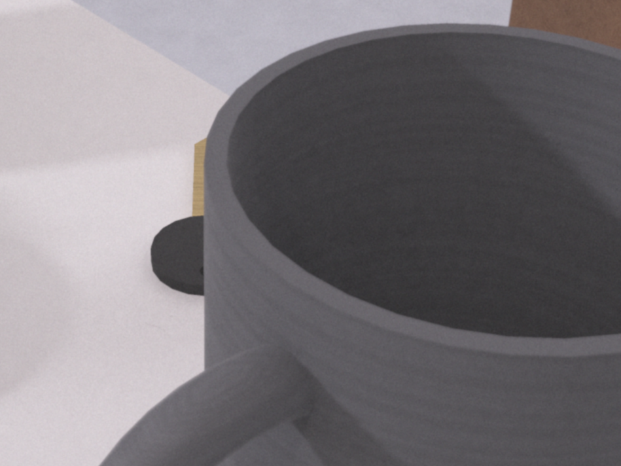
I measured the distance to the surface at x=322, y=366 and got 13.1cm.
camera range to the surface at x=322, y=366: 13.1cm
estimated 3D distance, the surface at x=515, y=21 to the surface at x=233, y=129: 127.3cm
